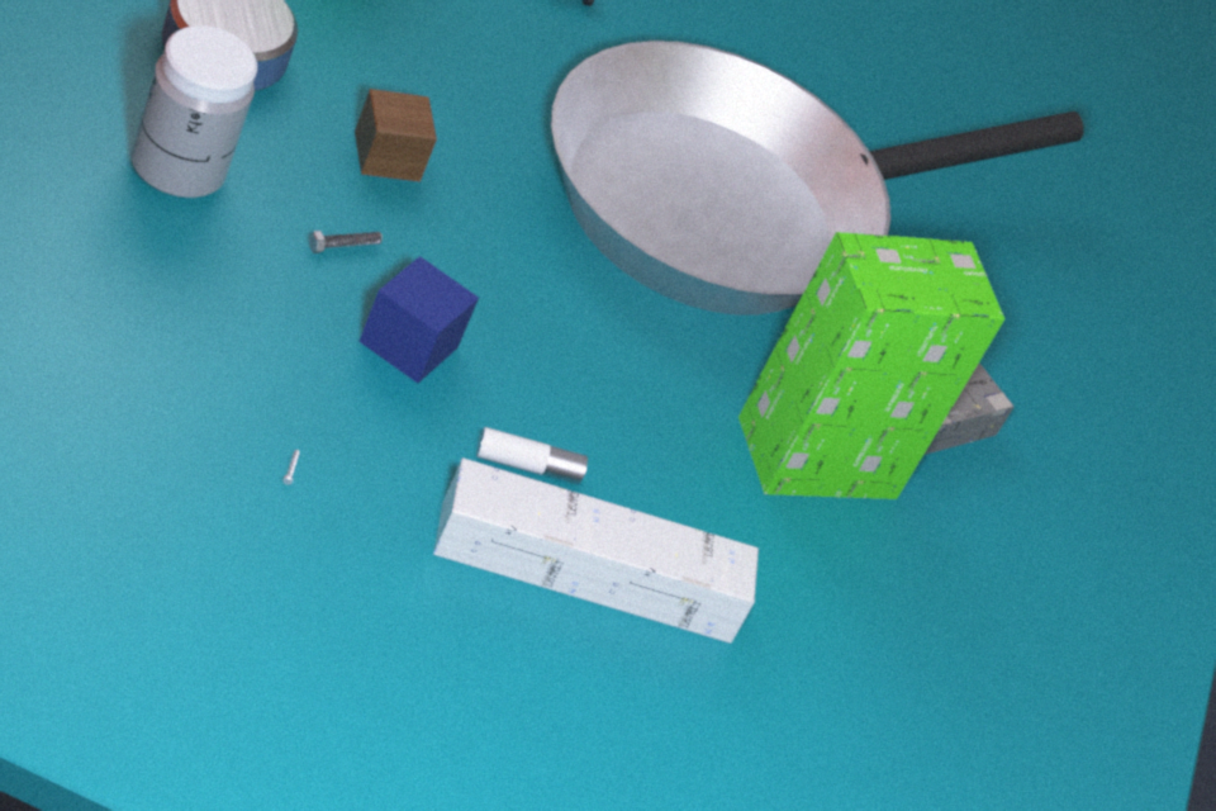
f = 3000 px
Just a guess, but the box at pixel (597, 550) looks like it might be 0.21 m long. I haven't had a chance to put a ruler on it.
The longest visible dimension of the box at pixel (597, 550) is 0.19 m.
